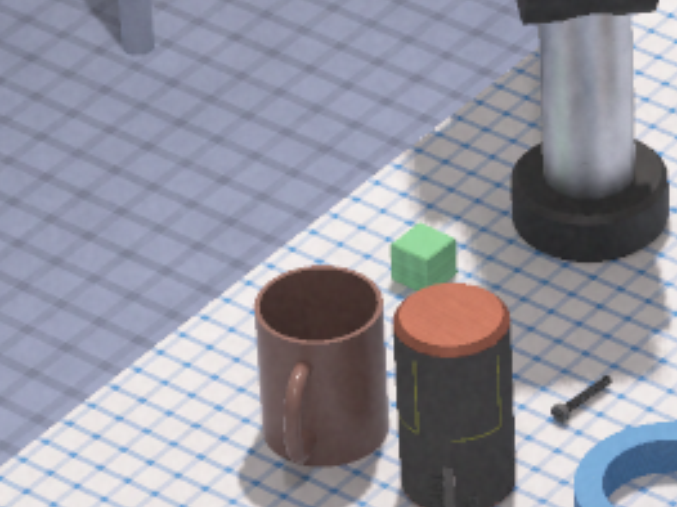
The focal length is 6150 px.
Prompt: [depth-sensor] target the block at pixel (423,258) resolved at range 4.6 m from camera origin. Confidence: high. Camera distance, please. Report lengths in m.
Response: 4.6

